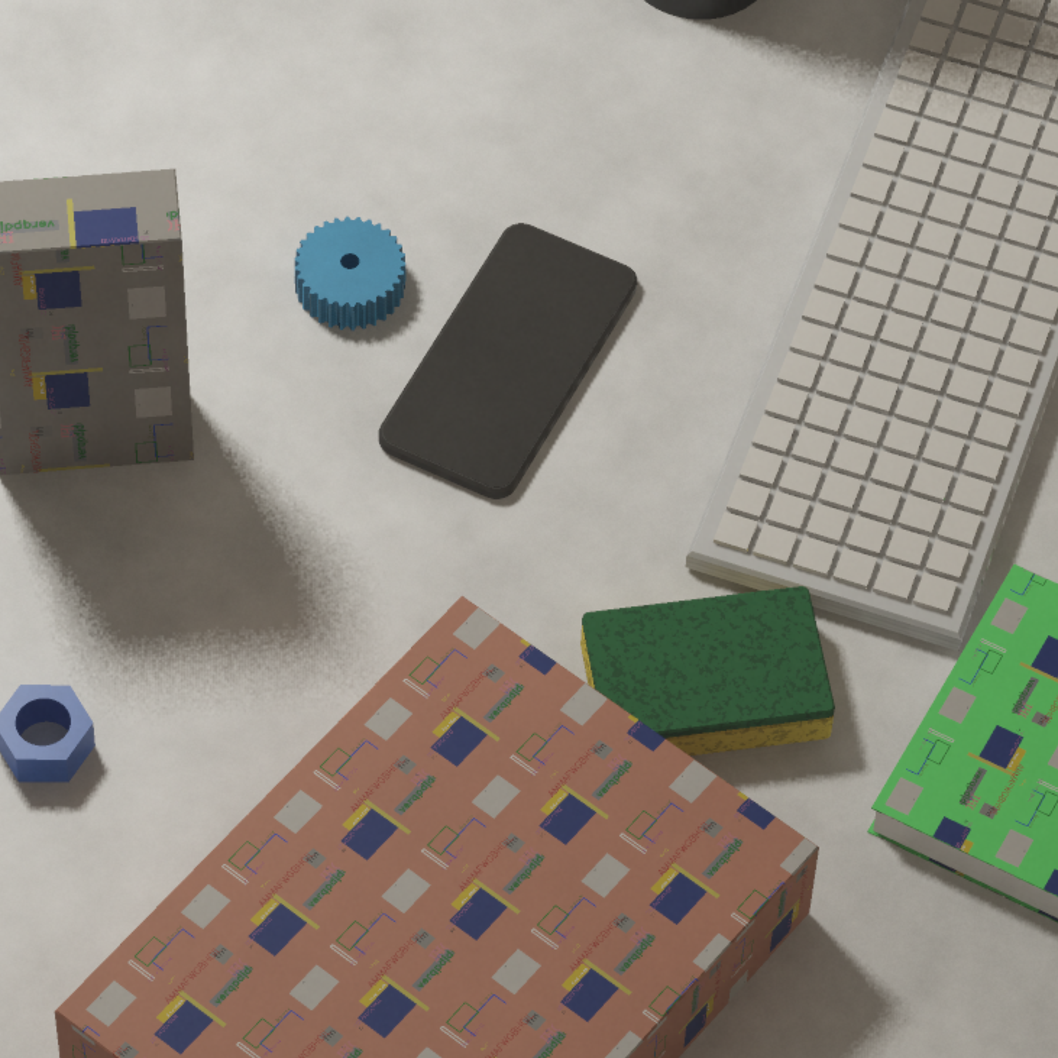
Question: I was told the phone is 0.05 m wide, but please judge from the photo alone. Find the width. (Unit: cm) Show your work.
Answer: Distance ≈ 238.5 cm
Endpoints: (445, 322), (569, 397)
Size in pixels = √((569 − 445)² + (397 − 322)²) = 145 px
Focal length ≈ 5110 px
True size = distance × size in pixels ÷ focal length = 238.5 × 145 ÷ 5110 = 6.8 cm
